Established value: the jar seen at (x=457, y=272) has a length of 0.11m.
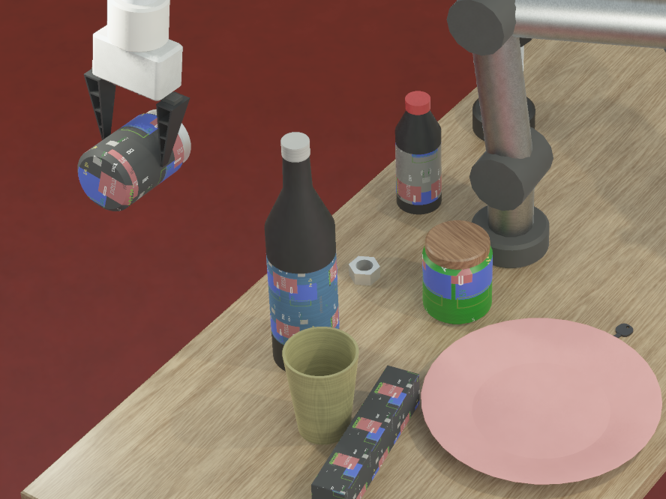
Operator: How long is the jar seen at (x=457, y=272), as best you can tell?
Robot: 0.11m
